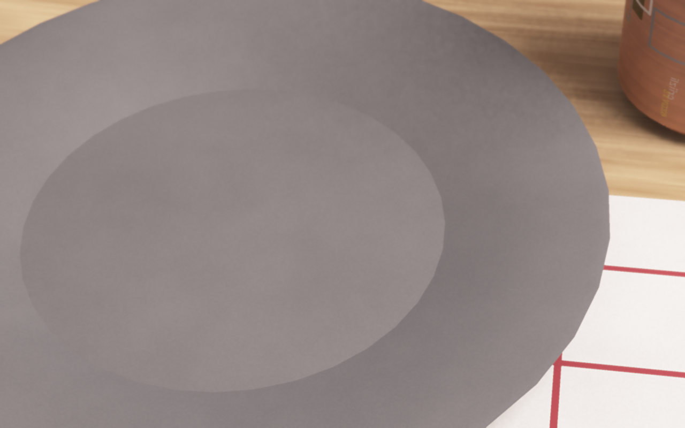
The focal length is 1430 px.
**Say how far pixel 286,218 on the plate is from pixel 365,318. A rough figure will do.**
0.05 meters.

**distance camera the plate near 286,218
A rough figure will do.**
0.43 meters.

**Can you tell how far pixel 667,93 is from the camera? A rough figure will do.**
0.44 meters.

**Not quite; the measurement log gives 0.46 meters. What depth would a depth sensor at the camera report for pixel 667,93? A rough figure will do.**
0.46 meters.

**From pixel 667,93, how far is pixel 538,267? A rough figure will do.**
0.09 meters.

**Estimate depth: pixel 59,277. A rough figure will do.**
0.43 meters.

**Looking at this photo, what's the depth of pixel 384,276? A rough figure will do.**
0.43 meters.

